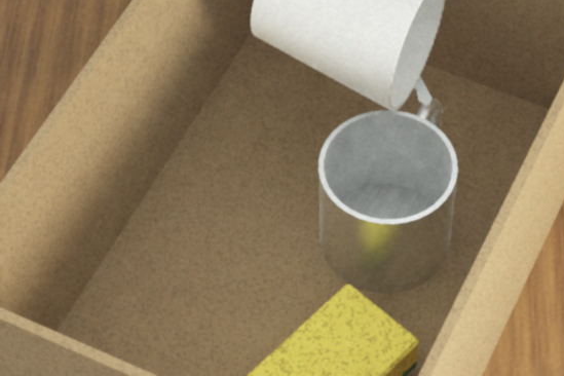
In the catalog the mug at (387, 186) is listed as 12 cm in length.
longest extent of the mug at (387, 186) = 12 cm
